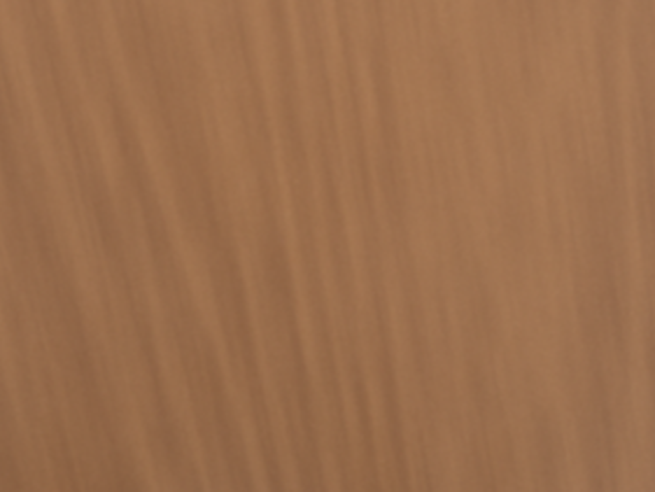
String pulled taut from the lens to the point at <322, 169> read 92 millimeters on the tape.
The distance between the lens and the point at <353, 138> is 91 millimeters.
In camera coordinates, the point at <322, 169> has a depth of 92 millimeters.
